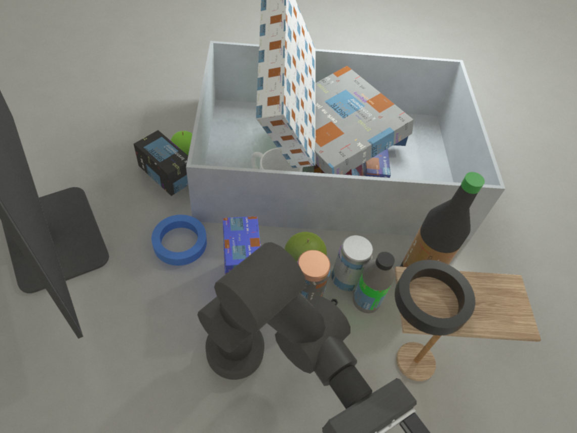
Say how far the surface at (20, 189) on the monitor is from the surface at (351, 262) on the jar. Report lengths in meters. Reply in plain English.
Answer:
The Euclidean distance from the surface at (20, 189) on the monitor to the surface at (351, 262) on the jar measures 0.546 metres.
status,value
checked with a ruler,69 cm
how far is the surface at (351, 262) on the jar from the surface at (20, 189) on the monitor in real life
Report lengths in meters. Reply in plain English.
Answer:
The straight-line distance between the surface at (20, 189) on the monitor and the surface at (351, 262) on the jar is 0.69 metres.
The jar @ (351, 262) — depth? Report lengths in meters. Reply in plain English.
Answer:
Relative to the camera, the jar @ (351, 262) sits at a depth of 1.103 metres.
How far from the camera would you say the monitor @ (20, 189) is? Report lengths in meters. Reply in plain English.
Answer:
Along the camera's viewing axis, the monitor @ (20, 189) is 0.866 metres out.
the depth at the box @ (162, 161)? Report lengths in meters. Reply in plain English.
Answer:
The z-distance from the camera to the box @ (162, 161) is 1.288 metres.
